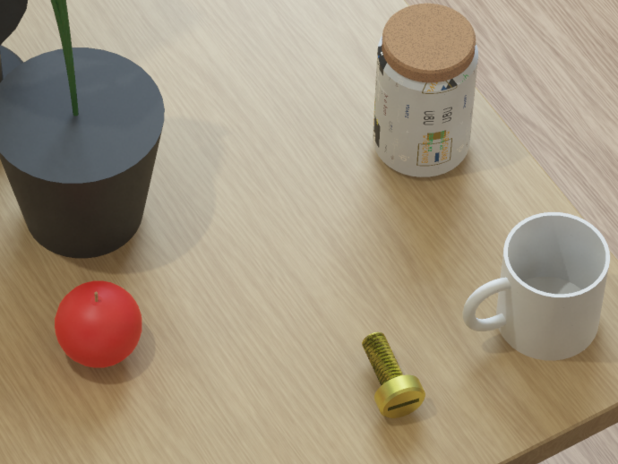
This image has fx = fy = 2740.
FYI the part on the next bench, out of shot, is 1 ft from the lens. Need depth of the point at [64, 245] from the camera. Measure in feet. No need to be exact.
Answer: 7
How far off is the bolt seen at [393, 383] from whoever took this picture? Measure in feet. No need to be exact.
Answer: 7
